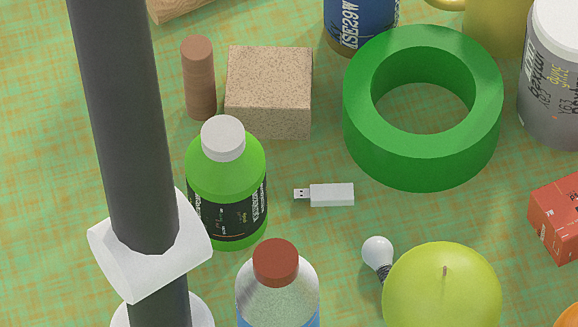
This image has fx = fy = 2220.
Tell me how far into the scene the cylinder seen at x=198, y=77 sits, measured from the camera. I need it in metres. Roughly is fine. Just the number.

1.6

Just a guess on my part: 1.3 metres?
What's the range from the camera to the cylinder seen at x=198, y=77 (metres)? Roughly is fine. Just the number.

1.6

